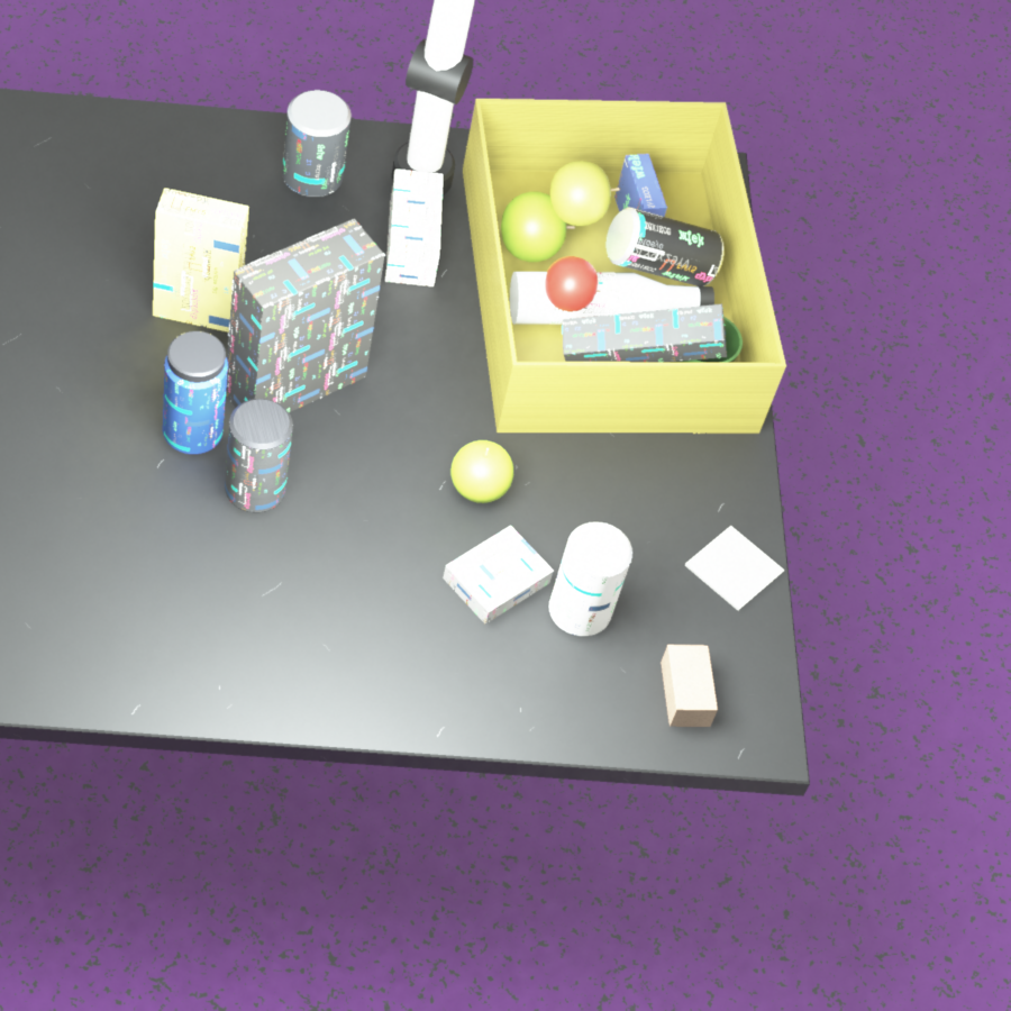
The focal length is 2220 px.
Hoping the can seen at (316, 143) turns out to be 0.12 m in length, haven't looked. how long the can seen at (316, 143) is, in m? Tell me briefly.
Around 0.13 m long.
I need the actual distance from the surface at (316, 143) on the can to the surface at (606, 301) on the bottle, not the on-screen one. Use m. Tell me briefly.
Straight line: 0.38 m.
